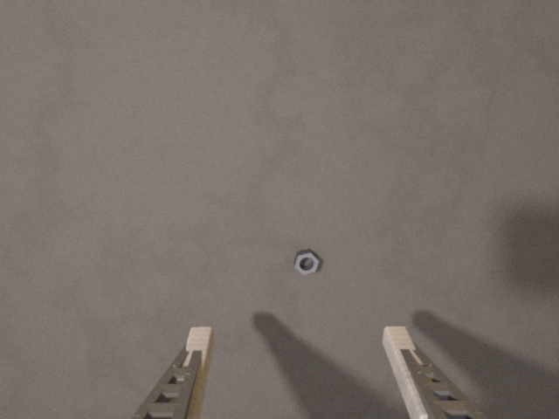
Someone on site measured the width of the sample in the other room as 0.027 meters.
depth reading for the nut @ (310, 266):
0.177 meters
